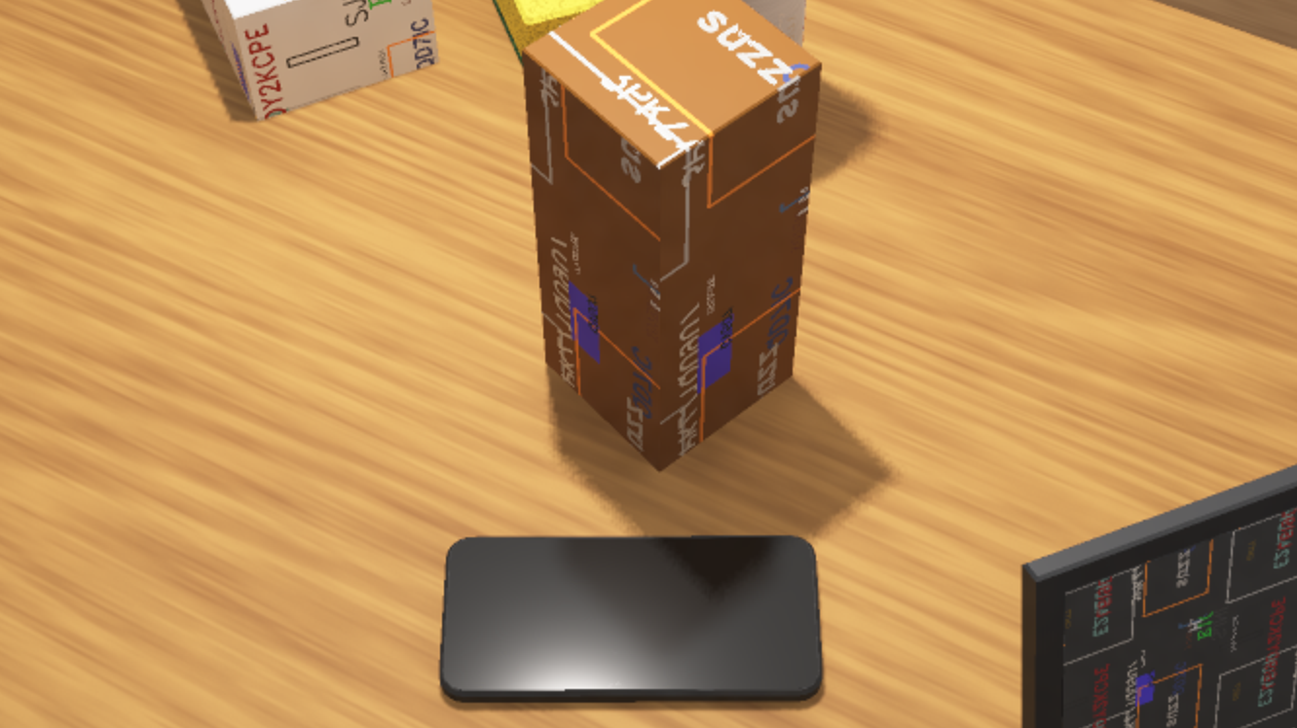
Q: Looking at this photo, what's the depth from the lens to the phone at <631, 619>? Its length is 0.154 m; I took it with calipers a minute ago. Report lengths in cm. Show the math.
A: Actual size = 15.4 cm (your figure)
Edge pixels: (443, 618), (818, 618)
Size in pixels = 818 - 443 = 375 px
Focal length ≈ 2010 px
Distance = focal length · actual size / size in pixels = 2010 · 15.4 / 375 = 82.5 cm
